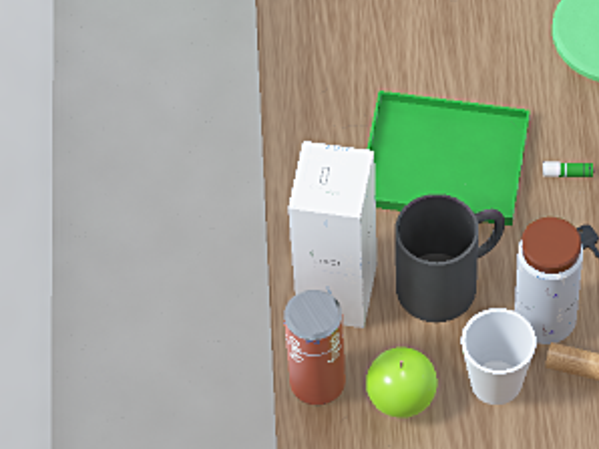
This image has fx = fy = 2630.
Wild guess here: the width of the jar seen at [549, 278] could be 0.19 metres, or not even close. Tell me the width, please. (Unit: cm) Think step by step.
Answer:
Distance from the camera: about 244.6 cm
Opposite edges: (516, 278), (580, 282)
Size in pixels = sqrt((580 - 516)^2 + (282 - 278)^2) = 64 px
Actual size = distance from the camera * size in pixels / focal length = 244.6 * 64 / 2630 = 6.0 cm
